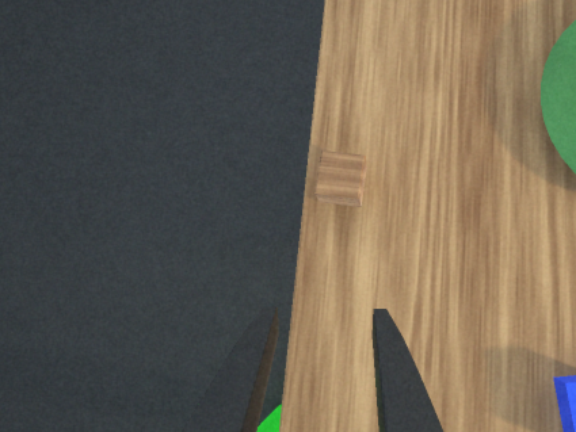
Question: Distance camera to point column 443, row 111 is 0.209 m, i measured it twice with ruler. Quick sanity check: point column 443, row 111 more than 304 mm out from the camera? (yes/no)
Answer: No

